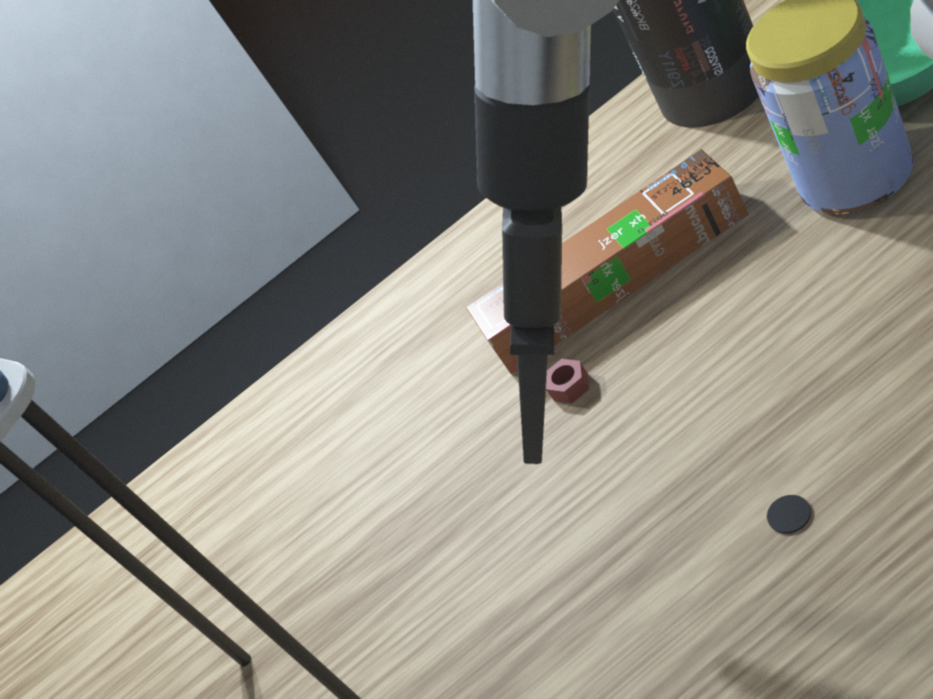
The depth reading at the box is 893 mm.
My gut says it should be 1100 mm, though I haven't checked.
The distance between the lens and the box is 893 mm.
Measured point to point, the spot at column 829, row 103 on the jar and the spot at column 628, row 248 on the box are 165 mm apart.
